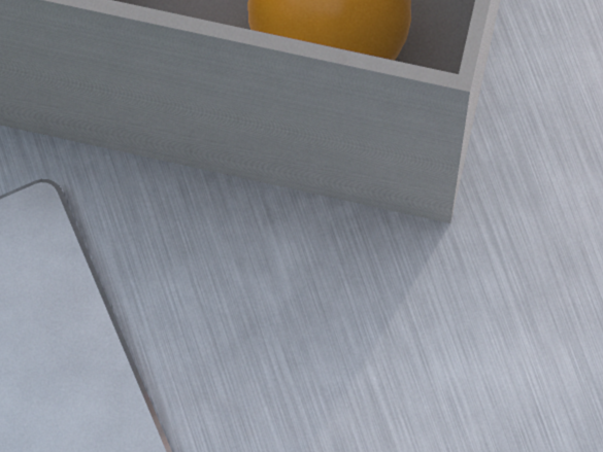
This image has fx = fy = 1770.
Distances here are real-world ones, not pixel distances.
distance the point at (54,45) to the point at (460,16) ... 22.6 centimeters
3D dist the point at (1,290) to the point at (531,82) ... 24.6 centimeters
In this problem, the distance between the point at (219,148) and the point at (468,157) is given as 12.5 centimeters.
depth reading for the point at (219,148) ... 78.1 centimeters
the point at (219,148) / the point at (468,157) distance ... 12.5 centimeters
